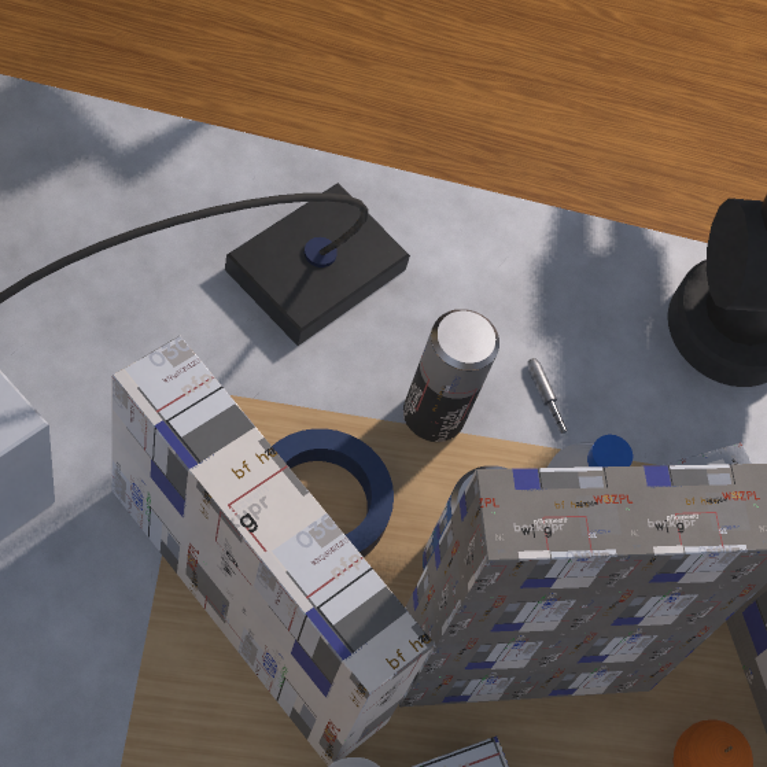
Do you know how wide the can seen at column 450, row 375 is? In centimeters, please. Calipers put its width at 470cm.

470cm can't be right. It looks like about 5.2cm.

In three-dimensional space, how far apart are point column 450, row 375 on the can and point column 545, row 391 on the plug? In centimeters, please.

~15.6cm

